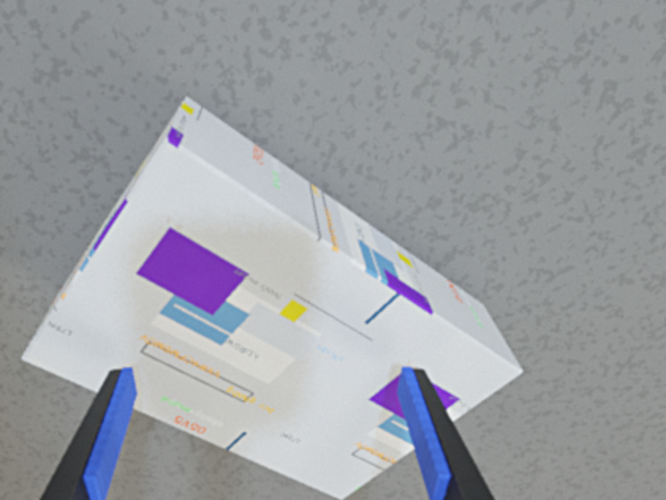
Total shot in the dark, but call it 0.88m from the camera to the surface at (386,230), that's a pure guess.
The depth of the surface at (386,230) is 0.15m.
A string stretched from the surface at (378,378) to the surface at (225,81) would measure 0.09m.
